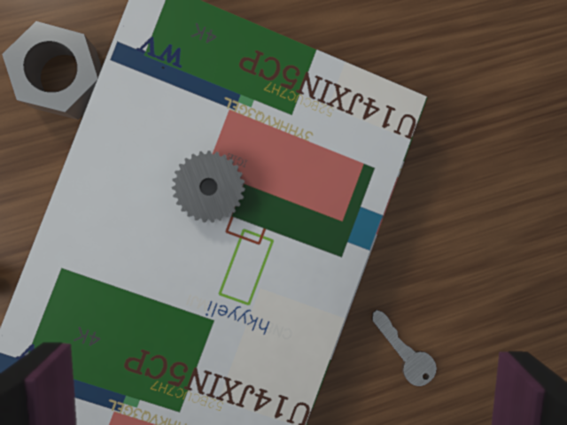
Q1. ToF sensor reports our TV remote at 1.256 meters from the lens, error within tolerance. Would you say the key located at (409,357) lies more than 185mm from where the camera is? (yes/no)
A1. Yes

